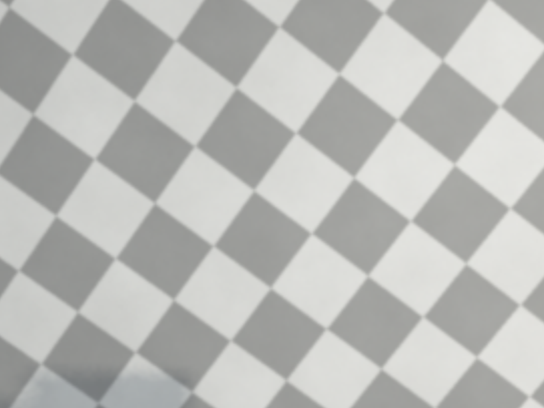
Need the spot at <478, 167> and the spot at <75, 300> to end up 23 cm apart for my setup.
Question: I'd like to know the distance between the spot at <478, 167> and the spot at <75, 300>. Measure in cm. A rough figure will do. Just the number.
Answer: 20

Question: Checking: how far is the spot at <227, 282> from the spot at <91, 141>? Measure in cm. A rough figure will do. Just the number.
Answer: 9

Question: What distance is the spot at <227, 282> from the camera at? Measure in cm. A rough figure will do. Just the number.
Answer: 34

